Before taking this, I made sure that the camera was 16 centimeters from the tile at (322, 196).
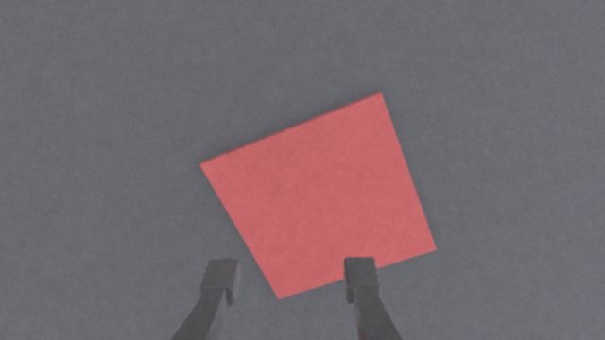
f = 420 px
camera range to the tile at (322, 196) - 16 centimeters
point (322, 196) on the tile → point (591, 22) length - 10.4 centimeters
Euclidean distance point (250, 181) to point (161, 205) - 3.8 centimeters
